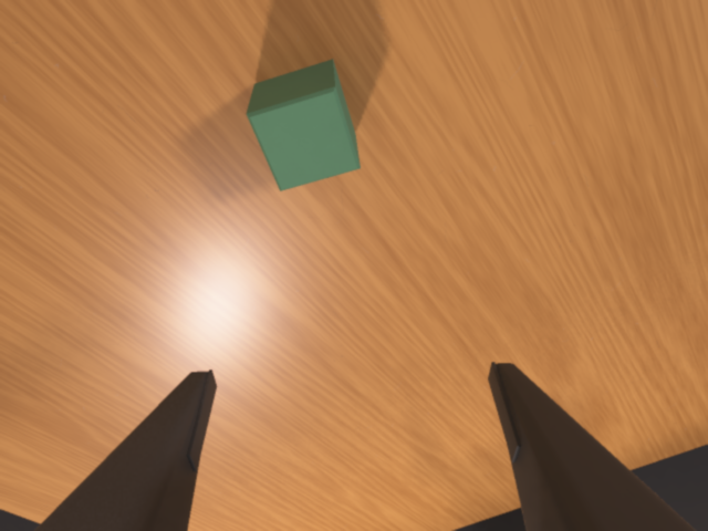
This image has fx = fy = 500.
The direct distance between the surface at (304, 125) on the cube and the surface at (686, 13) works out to 16.8 centimeters.
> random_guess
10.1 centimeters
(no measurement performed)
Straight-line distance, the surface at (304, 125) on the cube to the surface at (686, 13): 16.8 centimeters.
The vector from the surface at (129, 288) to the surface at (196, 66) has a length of 13.7 centimeters.
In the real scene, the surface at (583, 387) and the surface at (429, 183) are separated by 22.3 centimeters, point to point.
